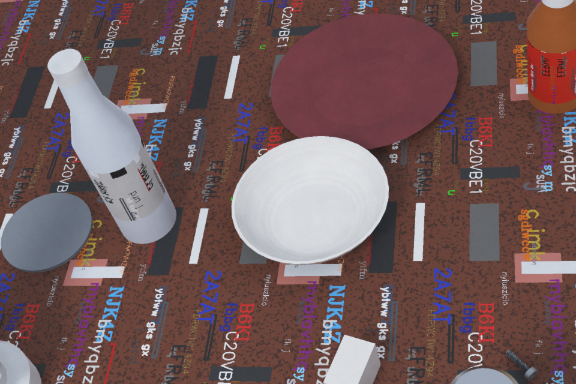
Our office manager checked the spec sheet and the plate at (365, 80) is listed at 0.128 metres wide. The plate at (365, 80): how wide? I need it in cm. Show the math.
Real size ~ 12.8 cm, as given
Answer: 12.8 cm
